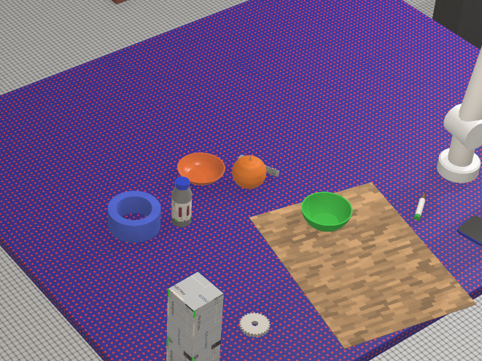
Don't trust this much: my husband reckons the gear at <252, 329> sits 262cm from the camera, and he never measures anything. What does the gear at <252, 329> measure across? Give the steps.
Depth: about 241.1 cm
Opposite edges: (239, 324), (269, 324)
Size in the image = 269 - 239 = 30 px
Focal length: about 1230 px
True size = depth * size in the image / focal length = 241.1 * 30 / 1230 = 5.9 cm
